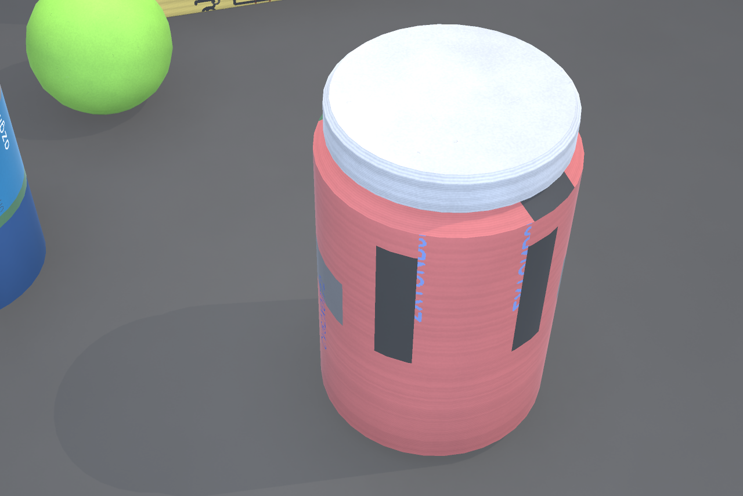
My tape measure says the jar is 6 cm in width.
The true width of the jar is 6 cm.
